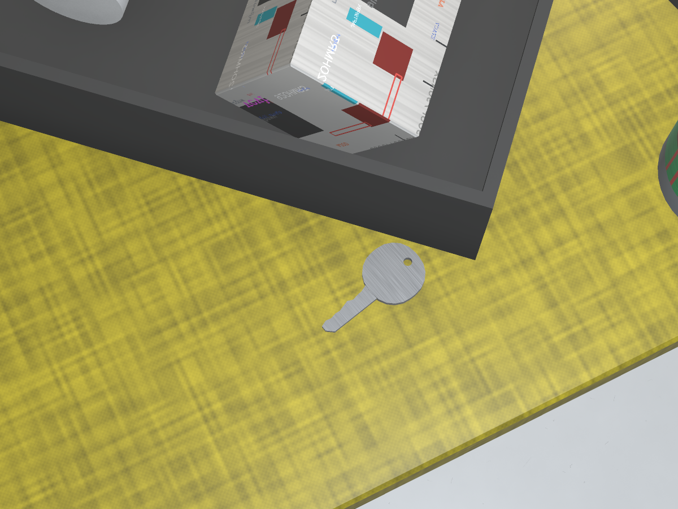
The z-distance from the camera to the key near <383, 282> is 24.1 in.
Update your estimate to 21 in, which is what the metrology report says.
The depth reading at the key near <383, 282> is 21 in.
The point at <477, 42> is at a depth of 22.2 in.
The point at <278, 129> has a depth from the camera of 21.7 in.
